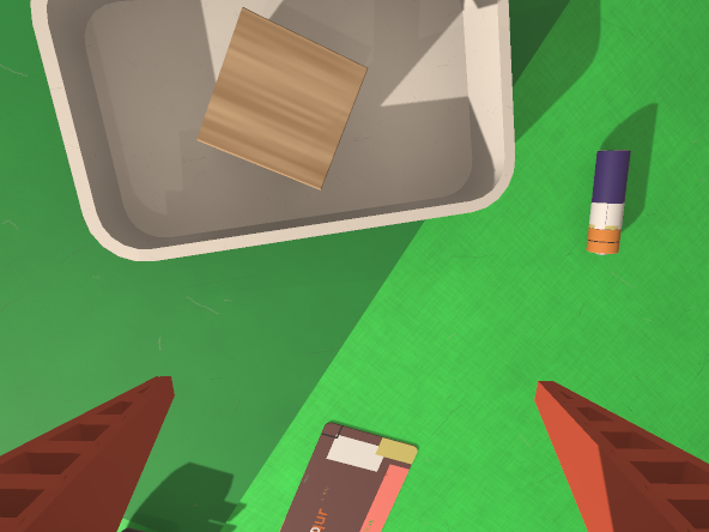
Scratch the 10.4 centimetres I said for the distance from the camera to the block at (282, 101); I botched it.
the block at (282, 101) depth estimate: 14.4 centimetres
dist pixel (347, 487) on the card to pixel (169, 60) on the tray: 22 centimetres
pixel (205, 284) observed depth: 19.8 centimetres
